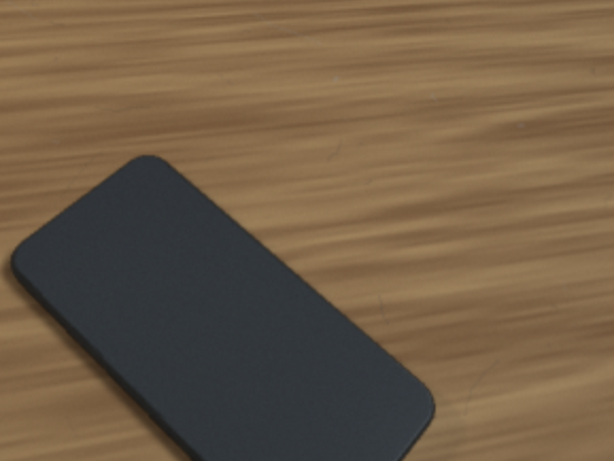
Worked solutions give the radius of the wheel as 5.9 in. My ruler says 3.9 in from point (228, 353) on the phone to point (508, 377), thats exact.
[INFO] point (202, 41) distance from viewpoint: 12.3 in
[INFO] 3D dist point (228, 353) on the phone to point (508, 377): 3.9 in
